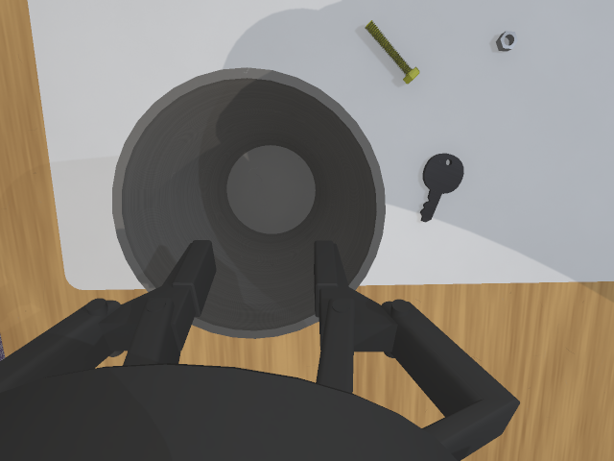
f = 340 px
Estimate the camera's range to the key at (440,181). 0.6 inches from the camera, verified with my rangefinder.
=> About 9 inches, going by the photo. Is 0.6 inches a typo?
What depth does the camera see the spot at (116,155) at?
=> 8 inches
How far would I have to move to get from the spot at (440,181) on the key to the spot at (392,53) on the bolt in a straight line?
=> 3 inches
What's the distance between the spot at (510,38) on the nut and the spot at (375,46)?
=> 3 inches
